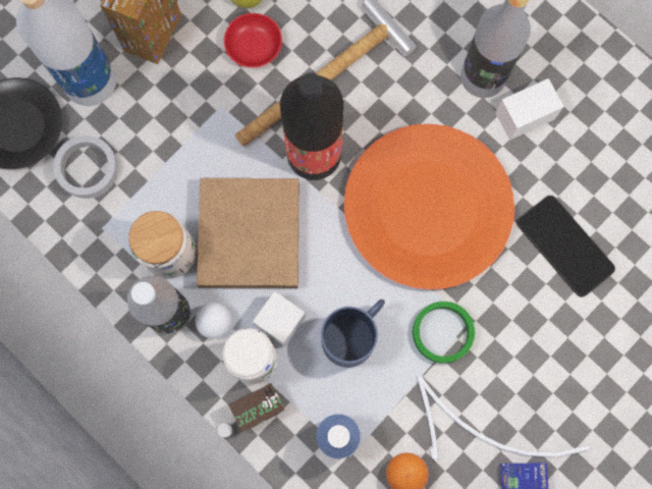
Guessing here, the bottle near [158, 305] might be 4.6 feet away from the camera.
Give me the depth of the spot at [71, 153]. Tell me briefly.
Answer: The spot at [71, 153] has a depth from the camera of 4.9 feet.
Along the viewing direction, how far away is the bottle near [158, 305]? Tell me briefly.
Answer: The bottle near [158, 305] is at a depth of 4.2 feet.
